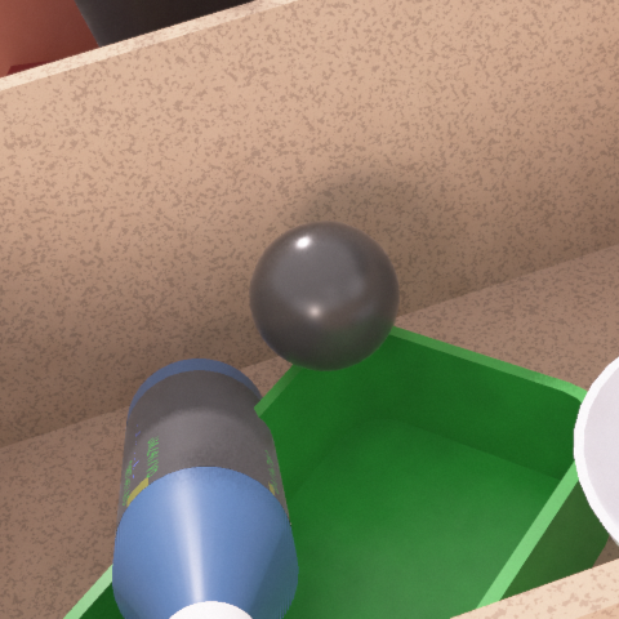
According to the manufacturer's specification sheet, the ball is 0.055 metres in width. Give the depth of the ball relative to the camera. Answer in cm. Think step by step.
Real span = 5.5 cm (your figure)
Edge pixels: (249, 295), (399, 295)
Span in pixels = 399 - 249 = 150 px
Focal length ≈ 1260 px
Depth = focal length · real span / span in pixels = 1260 · 5.5 / 150 = 46.2 cm
